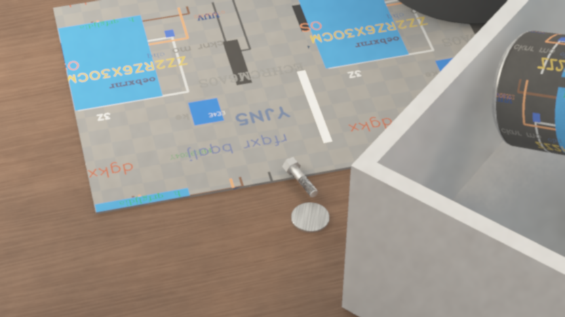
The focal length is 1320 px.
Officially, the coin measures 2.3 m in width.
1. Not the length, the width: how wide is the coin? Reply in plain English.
Roughly 2.3 centimetres. The 2.3 m figure must have the wrong number or unit.
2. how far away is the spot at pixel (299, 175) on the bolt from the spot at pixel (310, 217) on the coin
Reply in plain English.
It's about 3.1 centimetres.
